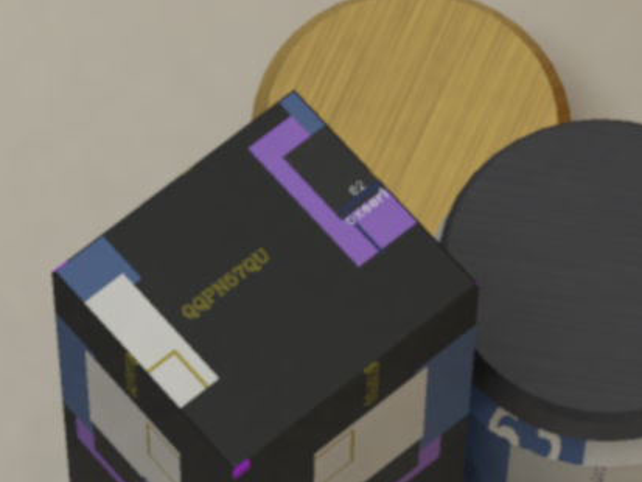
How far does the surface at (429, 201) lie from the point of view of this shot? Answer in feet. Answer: 4.7 feet
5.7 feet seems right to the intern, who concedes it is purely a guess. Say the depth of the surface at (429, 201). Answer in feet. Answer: 4.7 feet
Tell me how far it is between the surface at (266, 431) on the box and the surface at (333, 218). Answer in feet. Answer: 0.2 feet
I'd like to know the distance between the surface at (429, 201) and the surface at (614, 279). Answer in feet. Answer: 0.5 feet
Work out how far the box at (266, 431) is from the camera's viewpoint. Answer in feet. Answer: 4 feet
